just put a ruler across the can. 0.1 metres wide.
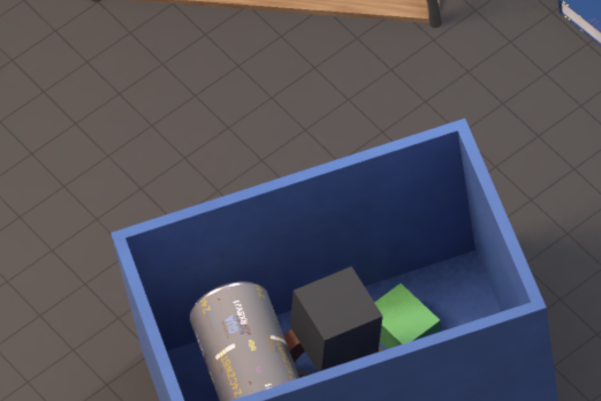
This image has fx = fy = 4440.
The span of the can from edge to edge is 0.1 metres.
